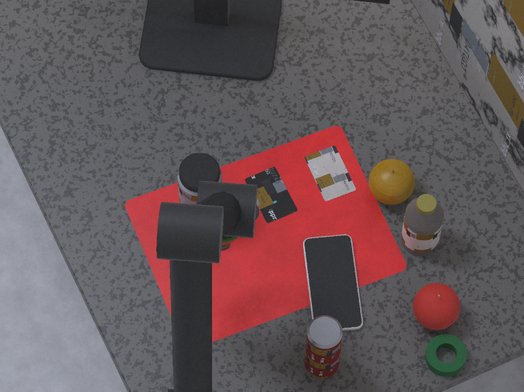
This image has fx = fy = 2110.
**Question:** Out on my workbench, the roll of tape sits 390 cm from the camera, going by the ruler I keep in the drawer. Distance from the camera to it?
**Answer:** The answer is 390 cm.

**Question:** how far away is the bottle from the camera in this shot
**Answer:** It's 389 cm away.

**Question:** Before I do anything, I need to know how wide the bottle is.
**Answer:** 7 cm

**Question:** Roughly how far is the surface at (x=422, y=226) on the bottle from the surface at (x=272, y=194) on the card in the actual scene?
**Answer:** I get 32 cm.

